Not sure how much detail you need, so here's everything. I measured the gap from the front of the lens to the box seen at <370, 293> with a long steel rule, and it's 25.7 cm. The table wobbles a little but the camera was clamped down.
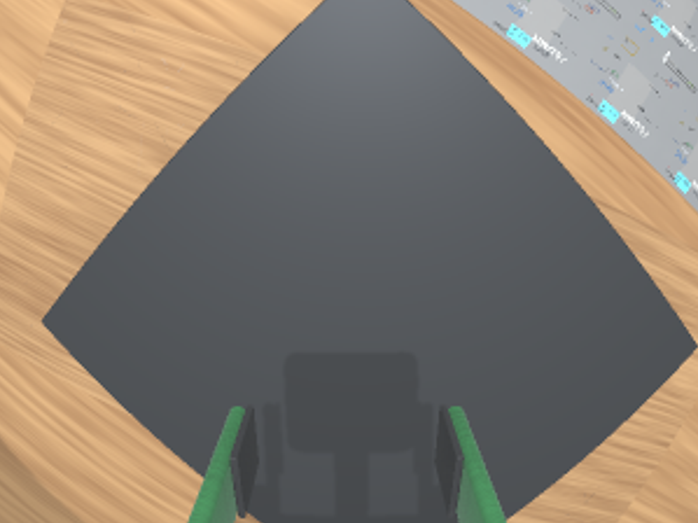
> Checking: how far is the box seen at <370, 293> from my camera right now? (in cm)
25.7 cm
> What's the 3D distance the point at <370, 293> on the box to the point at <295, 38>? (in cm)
13.2 cm
